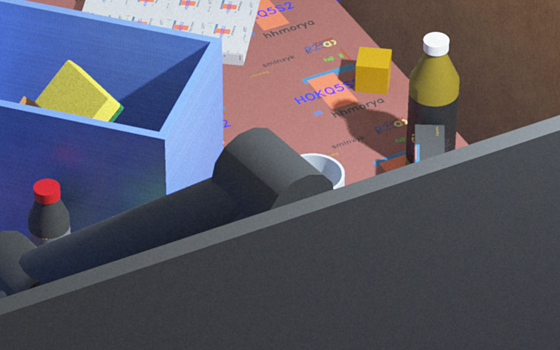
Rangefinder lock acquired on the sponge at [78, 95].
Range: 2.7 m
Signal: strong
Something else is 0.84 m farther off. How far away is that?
3.54 m
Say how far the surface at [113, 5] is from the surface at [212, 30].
0.12 m
